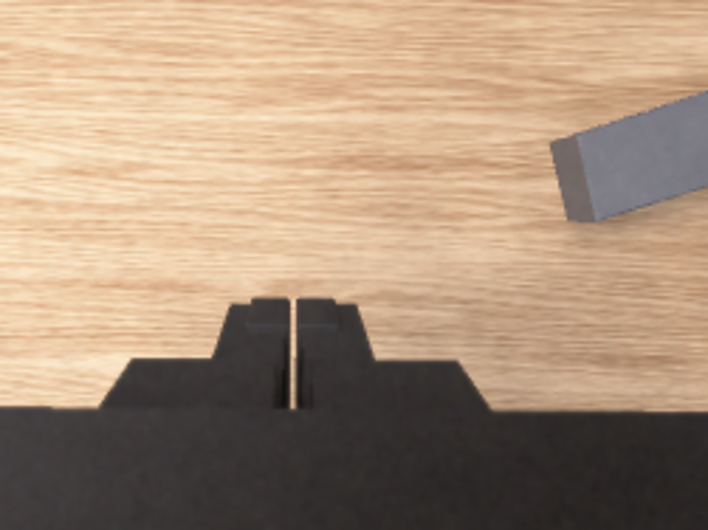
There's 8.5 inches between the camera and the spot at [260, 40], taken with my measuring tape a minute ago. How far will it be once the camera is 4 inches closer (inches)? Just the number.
4.5
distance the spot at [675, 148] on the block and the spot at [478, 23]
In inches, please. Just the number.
3.4
